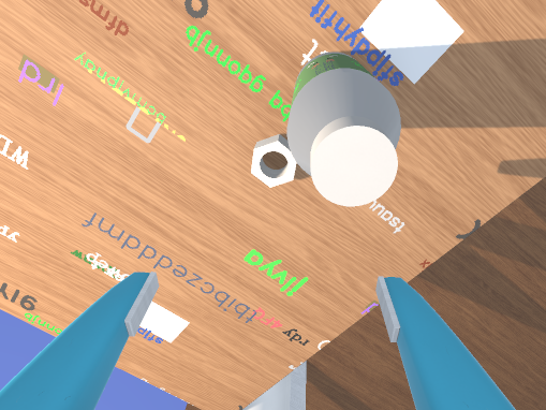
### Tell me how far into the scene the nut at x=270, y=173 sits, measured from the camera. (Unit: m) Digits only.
0.273

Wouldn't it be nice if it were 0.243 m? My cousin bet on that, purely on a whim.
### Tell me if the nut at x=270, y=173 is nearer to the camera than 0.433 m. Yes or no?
yes

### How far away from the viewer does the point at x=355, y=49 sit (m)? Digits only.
0.237

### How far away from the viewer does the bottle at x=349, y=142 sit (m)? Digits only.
0.12

